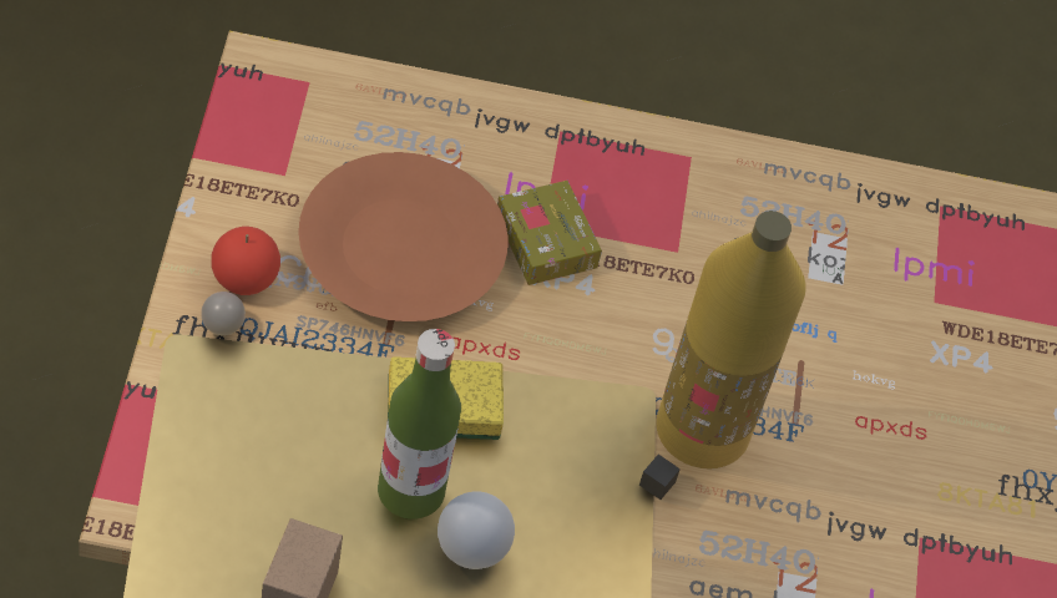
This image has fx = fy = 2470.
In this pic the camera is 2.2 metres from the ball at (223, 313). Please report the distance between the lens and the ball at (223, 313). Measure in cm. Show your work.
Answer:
Distance ≈ 220.0 cm (your figure)
Answer: 220.0 cm
